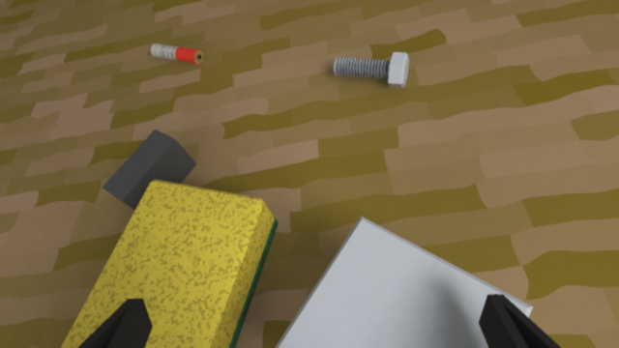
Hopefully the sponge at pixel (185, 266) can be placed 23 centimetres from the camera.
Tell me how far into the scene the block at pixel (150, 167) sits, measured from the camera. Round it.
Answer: 21 centimetres
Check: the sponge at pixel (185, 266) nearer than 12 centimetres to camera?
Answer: No
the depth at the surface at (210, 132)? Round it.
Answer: 25 centimetres
